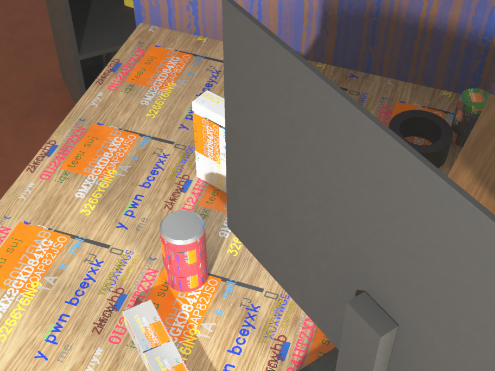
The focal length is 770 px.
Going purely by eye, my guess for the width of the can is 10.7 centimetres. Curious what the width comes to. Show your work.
Distance: about 111.9 cm
Edges: (162, 253), (205, 249)
Apparent span = sqrt((205 - 162)^2 + (253 - 249)^2) = 43 px
Real span = distance * apparent span / focal length = 111.9 * 43 / 770 = 6.2 cm
